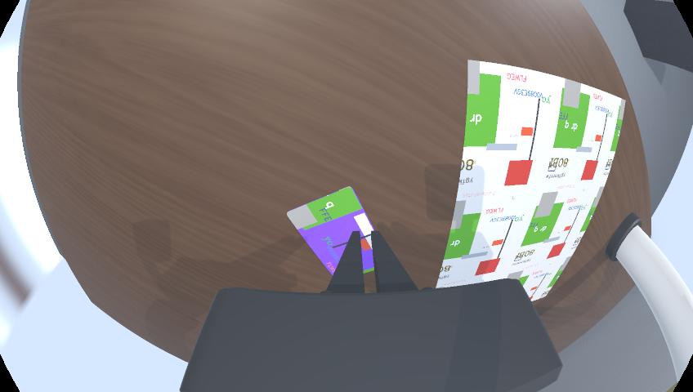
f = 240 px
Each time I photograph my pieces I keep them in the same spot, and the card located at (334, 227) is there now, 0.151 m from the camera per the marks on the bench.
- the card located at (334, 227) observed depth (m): 0.151
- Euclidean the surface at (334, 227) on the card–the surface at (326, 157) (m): 0.048
